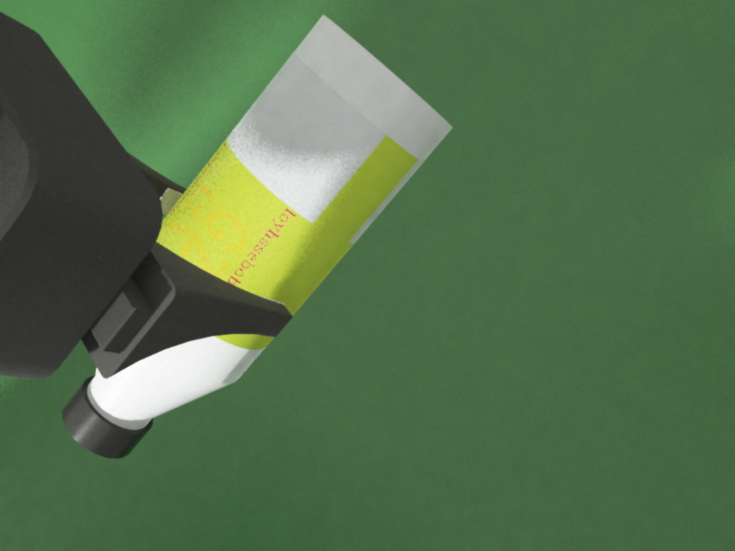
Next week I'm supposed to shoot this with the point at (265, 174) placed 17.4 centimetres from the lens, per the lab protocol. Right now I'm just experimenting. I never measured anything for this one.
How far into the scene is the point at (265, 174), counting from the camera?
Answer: 23 centimetres.
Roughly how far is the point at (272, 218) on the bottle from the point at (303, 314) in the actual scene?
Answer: 116.2 centimetres.
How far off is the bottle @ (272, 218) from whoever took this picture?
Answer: 23.2 centimetres.
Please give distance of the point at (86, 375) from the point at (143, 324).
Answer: 132.9 centimetres.
